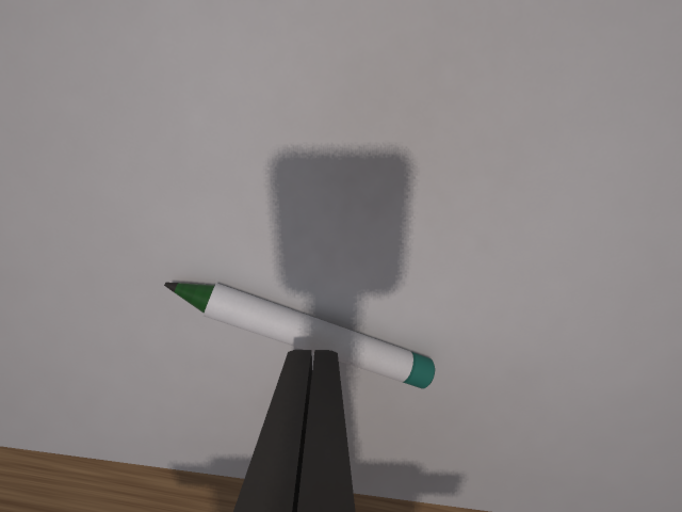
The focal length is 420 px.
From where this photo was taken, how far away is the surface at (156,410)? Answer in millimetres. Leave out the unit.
174

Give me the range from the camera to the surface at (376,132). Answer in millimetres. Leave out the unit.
103

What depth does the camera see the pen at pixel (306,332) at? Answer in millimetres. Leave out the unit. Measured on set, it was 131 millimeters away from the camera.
131

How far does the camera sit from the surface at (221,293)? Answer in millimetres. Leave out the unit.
126

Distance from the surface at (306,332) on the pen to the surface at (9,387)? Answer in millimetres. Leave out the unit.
130

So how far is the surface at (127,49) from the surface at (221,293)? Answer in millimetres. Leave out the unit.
66

